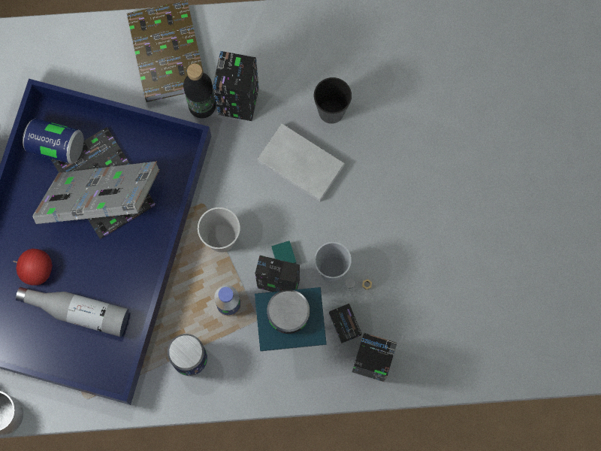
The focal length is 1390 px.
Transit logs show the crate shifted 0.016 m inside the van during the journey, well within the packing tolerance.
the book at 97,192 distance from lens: 2.86 m
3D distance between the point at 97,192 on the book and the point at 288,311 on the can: 0.47 m
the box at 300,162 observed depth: 2.98 m
